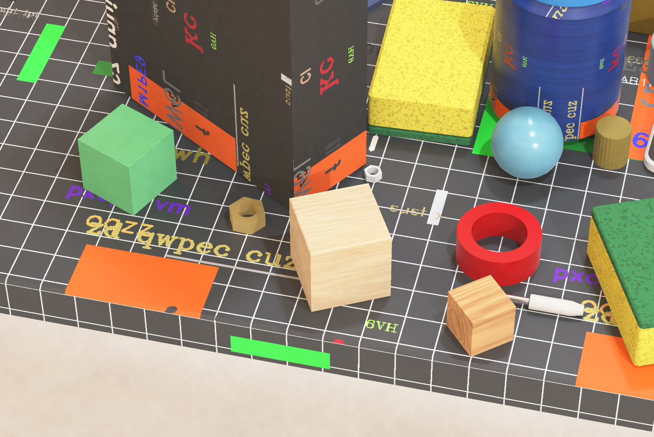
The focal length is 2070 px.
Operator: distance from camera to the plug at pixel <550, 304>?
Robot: 45.4 in
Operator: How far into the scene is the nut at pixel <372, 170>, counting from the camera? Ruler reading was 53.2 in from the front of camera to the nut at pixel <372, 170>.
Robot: 53.2 in
